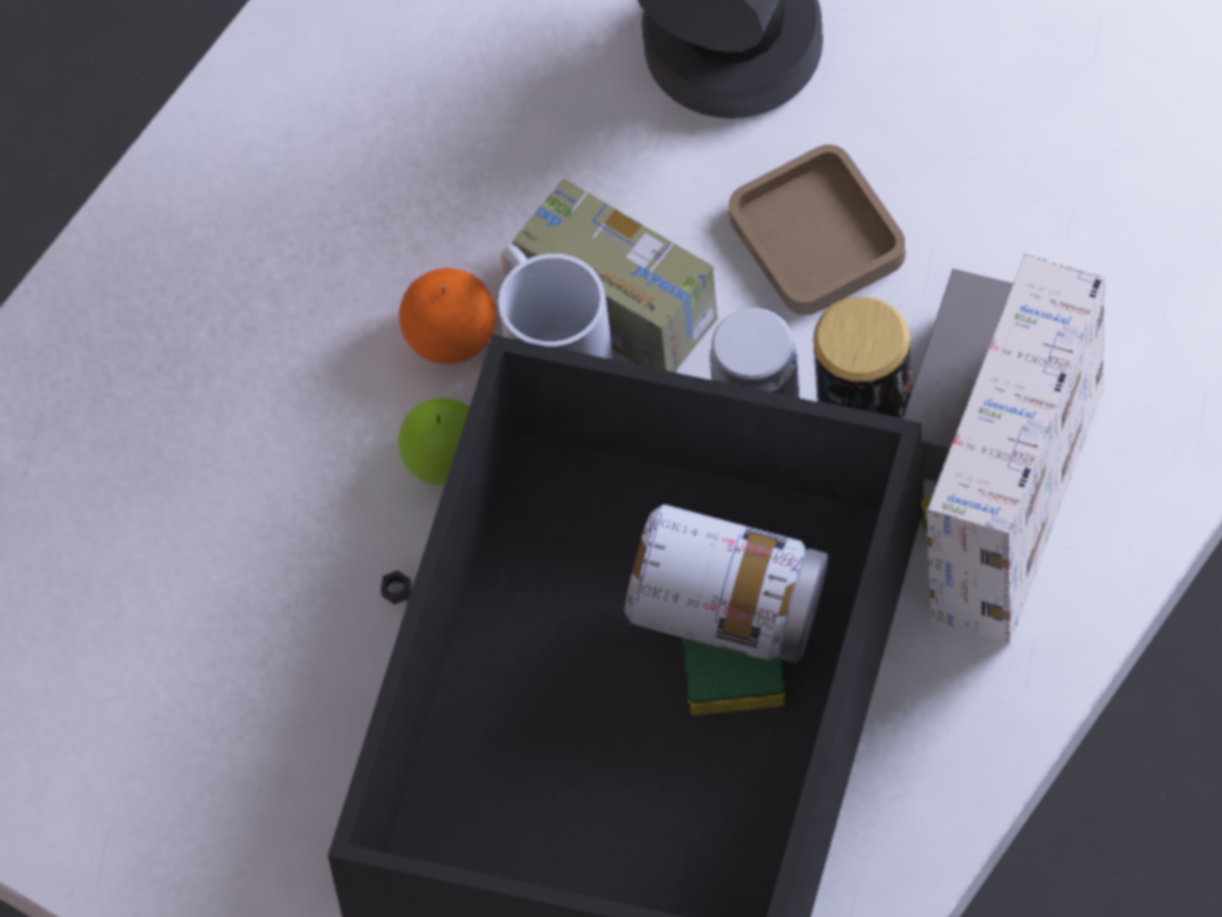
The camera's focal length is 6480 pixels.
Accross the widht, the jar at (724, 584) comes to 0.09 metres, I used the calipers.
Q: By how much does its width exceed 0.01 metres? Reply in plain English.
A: That would be 0.08 metres.
